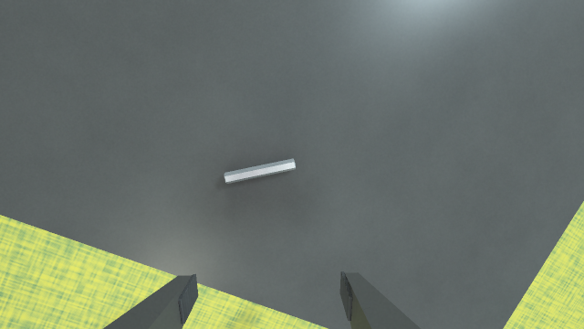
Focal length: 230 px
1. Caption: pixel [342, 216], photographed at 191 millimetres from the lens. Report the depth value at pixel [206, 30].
~156 millimetres
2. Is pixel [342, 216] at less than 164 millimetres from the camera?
No
